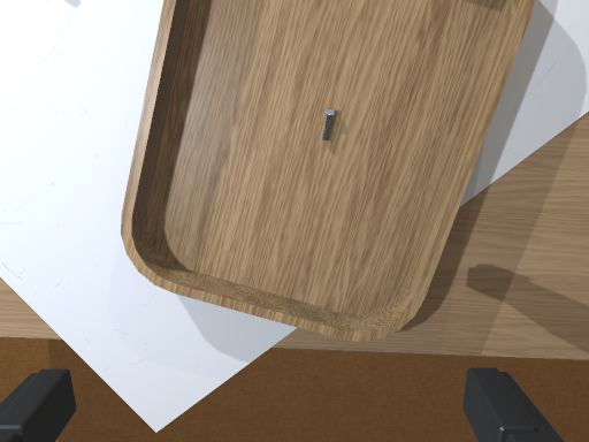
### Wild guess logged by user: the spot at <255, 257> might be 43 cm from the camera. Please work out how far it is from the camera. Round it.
36 cm

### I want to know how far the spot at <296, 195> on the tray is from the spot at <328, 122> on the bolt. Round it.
6 cm

